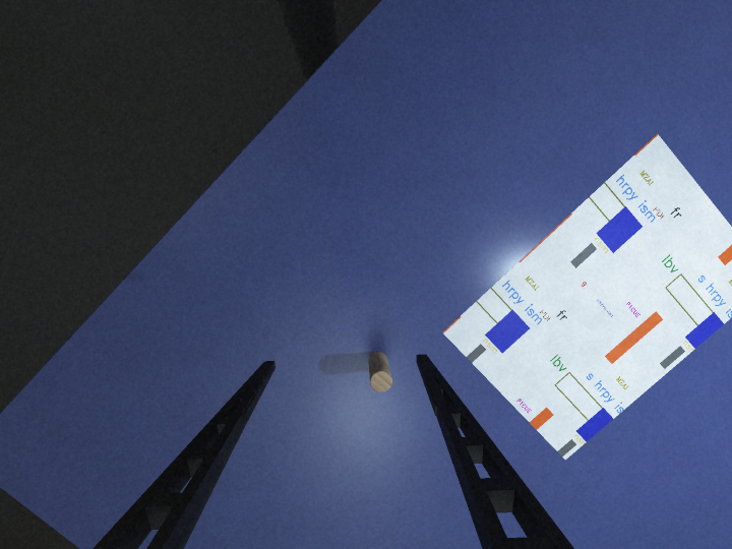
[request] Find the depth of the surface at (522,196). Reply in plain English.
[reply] The surface at (522,196) is at a depth of 294 millimeters.
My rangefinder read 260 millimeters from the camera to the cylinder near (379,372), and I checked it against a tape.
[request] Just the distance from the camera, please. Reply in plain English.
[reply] Along the camera's viewing axis, the cylinder near (379,372) is 260 millimeters out.
